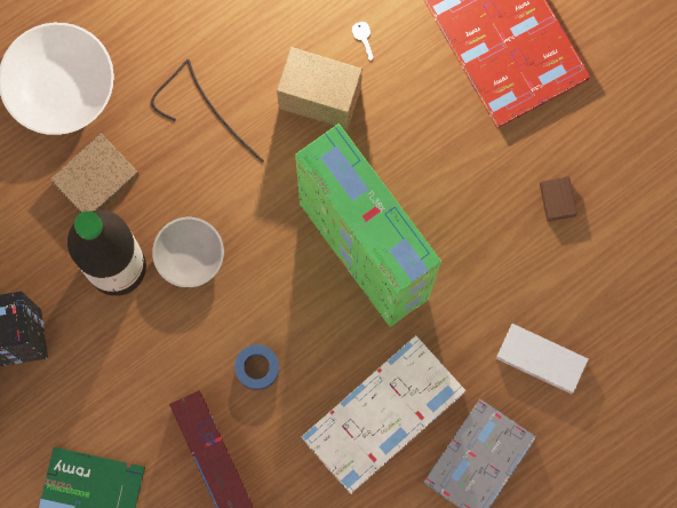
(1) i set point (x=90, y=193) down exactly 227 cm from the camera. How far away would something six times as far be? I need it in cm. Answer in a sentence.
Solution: That comes to 1362 cm.
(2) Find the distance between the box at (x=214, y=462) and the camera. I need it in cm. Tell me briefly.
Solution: 220 cm from the camera.
